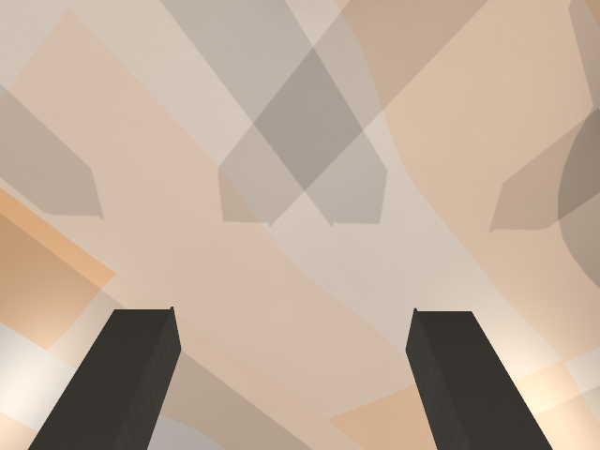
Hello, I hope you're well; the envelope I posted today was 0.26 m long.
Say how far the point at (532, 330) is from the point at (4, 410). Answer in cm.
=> 19.4 centimeters.
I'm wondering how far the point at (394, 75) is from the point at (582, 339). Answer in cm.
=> 11 centimeters.
